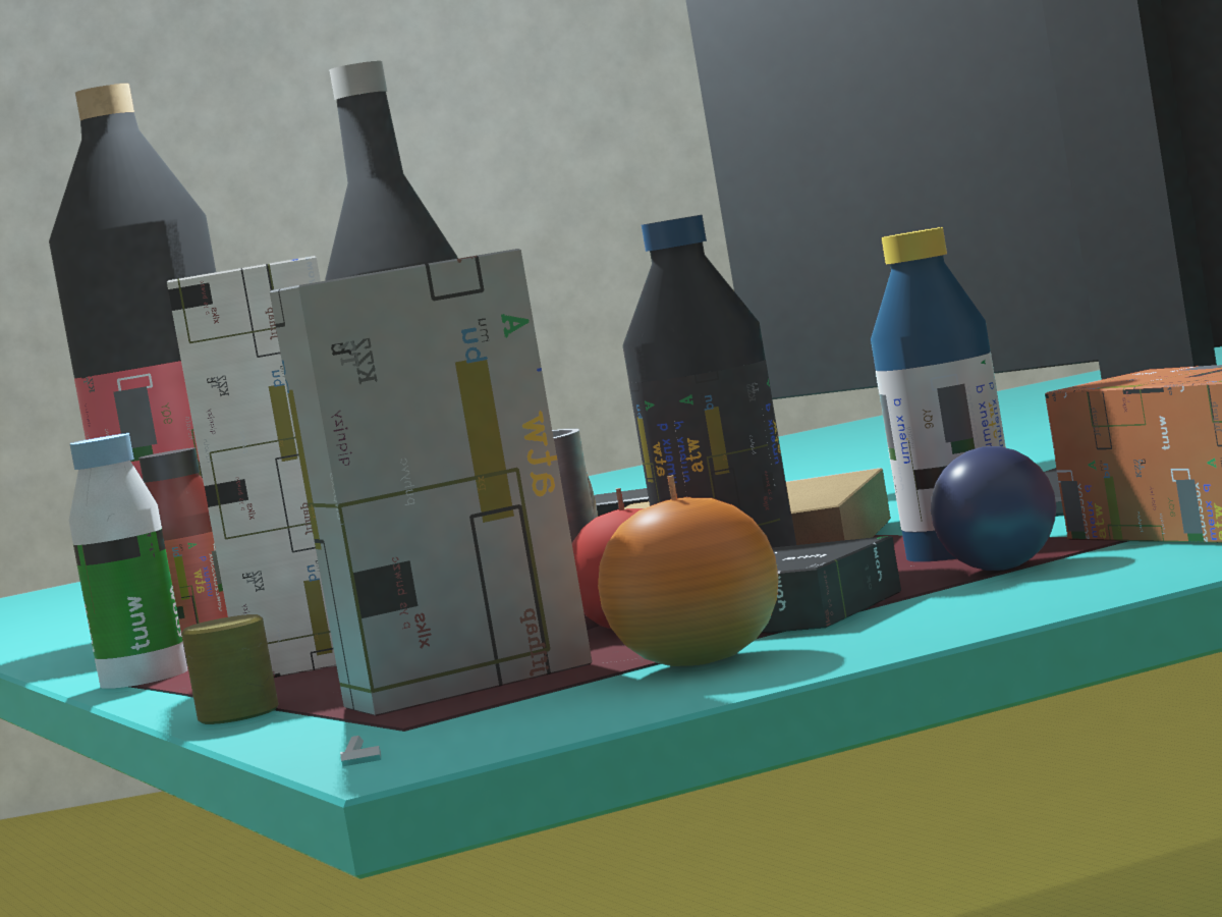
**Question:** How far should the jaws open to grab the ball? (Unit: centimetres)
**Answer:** Around 5.5 centimeters.

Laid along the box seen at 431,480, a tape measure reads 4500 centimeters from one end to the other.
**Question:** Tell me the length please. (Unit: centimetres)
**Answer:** That 4500 centimeters doesn't fit this picture. I'd estimate 18 centimeters.

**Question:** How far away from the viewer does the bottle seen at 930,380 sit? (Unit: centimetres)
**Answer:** Around 128.7 centimeters.

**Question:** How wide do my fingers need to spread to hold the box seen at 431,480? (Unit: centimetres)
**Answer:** Around 10.7 centimeters.

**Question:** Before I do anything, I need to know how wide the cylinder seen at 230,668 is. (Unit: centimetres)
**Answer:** Around 3.6 centimeters.

